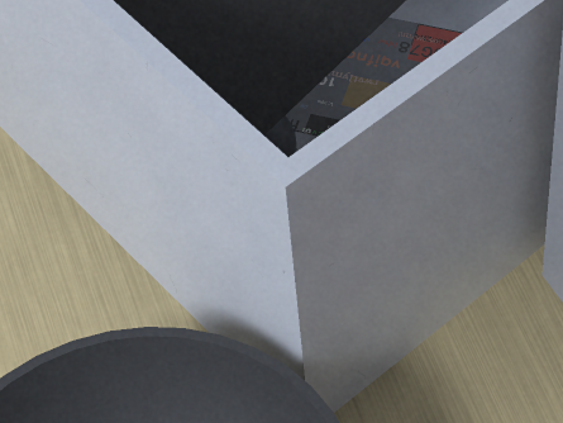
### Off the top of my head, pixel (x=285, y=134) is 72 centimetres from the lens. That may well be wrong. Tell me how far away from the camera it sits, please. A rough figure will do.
59 centimetres

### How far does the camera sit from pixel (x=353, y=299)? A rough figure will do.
53 centimetres

